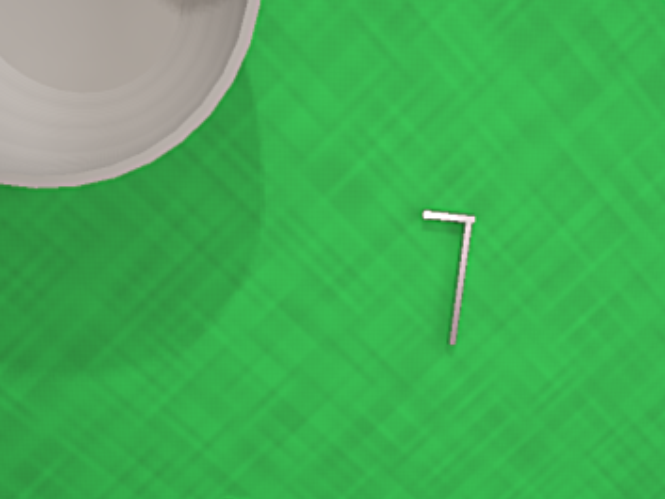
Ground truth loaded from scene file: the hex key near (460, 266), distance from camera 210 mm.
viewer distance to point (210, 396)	219 mm
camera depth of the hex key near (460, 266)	210 mm
